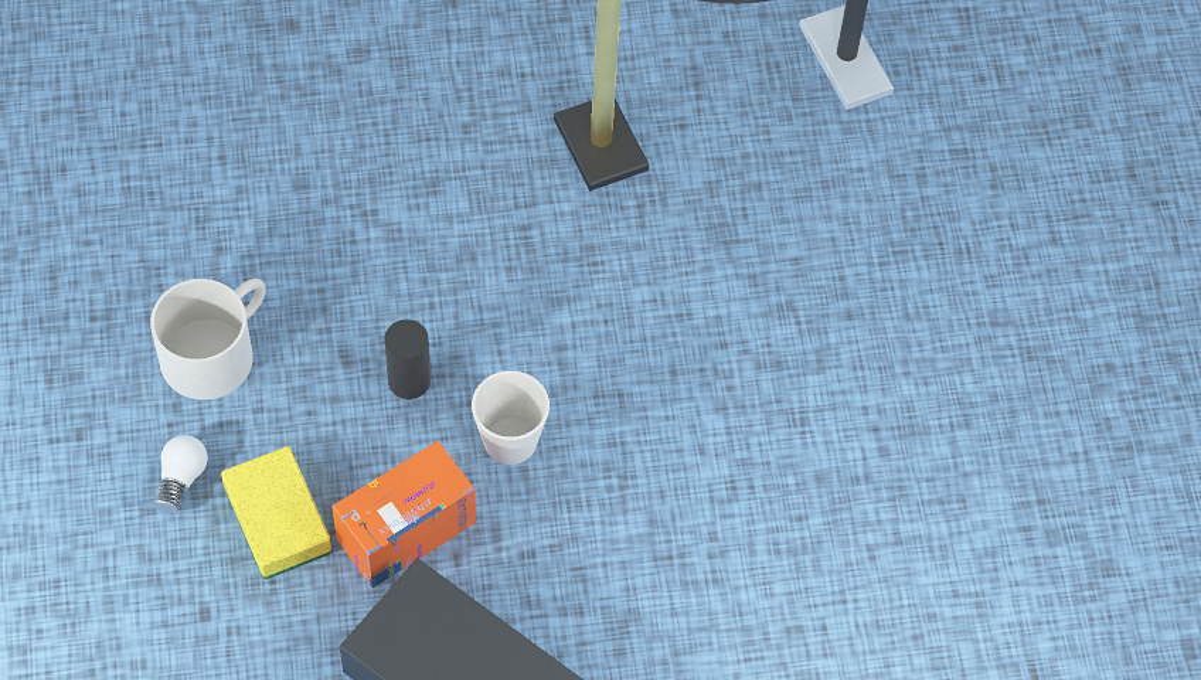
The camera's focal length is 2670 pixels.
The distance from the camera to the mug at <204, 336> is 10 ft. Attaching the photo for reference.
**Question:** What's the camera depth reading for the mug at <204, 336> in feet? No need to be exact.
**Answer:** 10 ft

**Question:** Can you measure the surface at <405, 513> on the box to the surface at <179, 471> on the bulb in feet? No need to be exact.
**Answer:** 1 ft

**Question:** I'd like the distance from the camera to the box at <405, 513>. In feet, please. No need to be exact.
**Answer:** 9 ft

